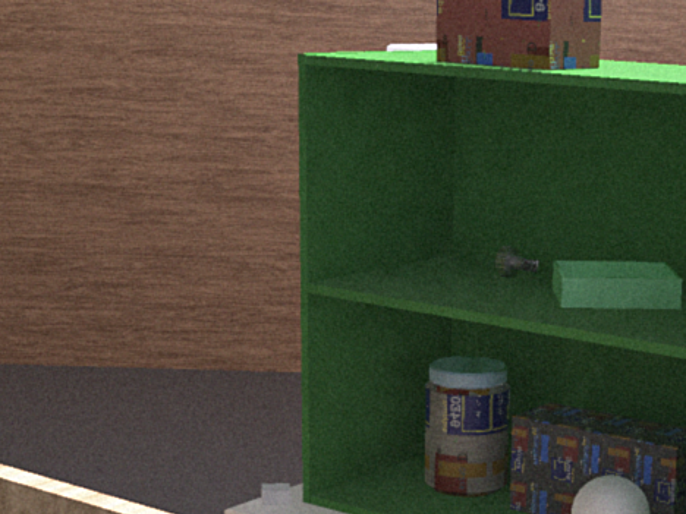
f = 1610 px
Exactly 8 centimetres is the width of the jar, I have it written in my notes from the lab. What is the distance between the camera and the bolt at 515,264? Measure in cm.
157 centimetres

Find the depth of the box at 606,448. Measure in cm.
148 centimetres

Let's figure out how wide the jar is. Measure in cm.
8 centimetres

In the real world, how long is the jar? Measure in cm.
14 centimetres

